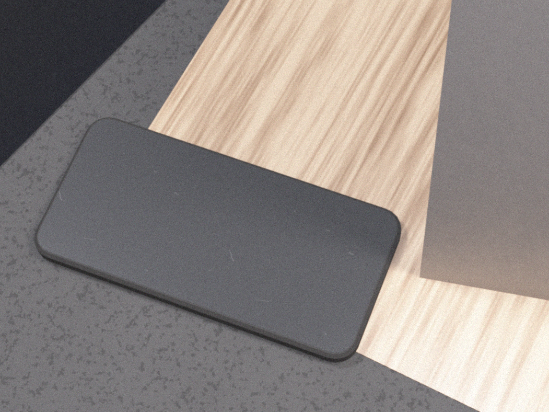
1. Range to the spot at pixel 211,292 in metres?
0.565 m.
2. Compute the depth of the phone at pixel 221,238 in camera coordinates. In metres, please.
0.575 m.
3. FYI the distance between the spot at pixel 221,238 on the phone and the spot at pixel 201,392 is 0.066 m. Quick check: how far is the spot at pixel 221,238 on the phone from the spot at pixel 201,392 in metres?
0.066 m.
